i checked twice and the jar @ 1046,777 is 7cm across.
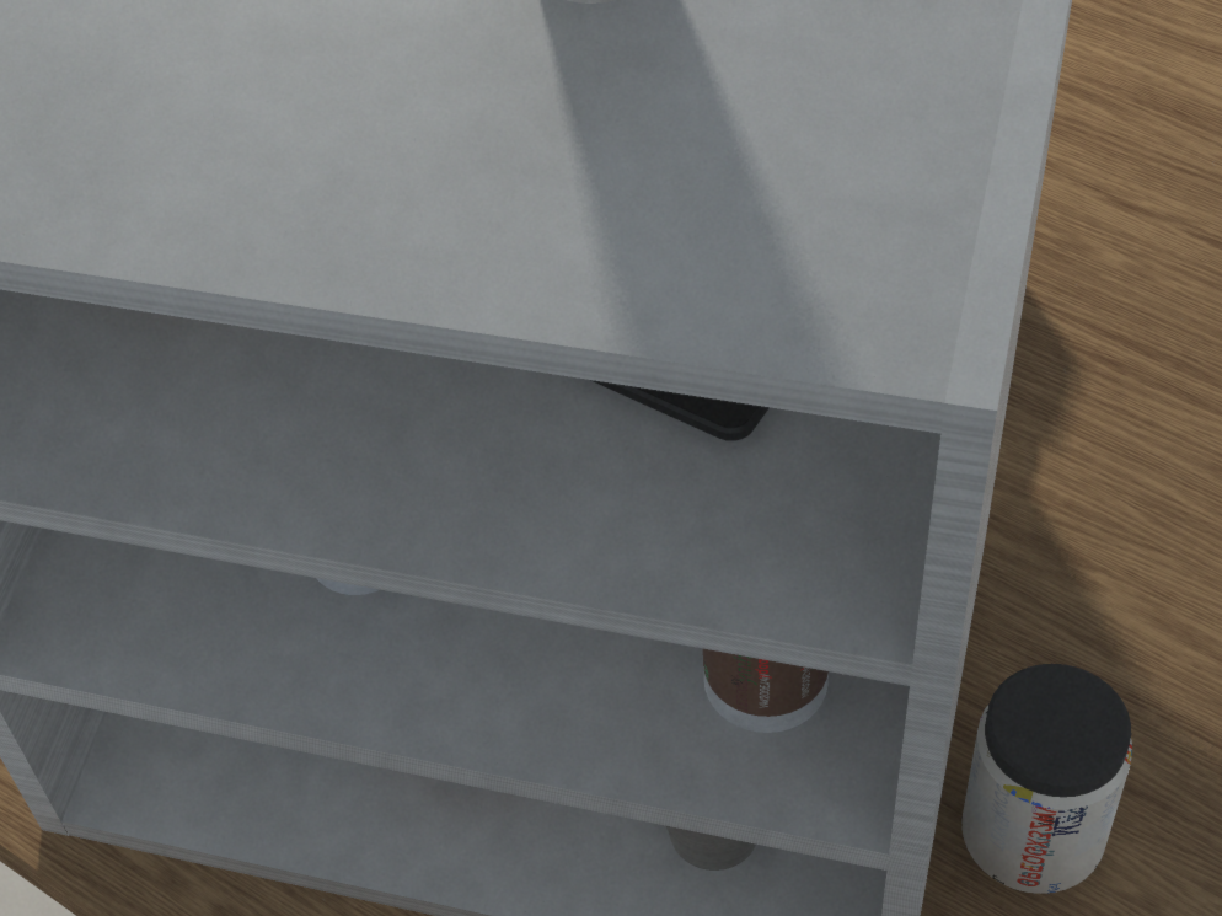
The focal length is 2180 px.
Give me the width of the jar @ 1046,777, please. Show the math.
Physical span ~ 7.0 cm (from the question)
There's nothing to calculate: the width is 7.0 cm.
